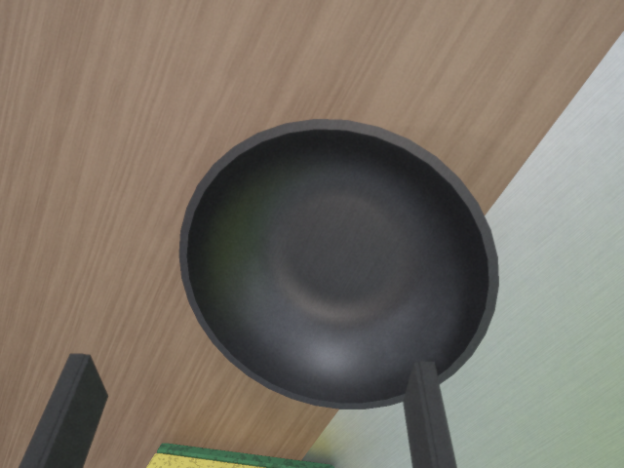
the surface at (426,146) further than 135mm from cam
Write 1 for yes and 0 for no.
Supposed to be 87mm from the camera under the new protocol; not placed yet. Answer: 1
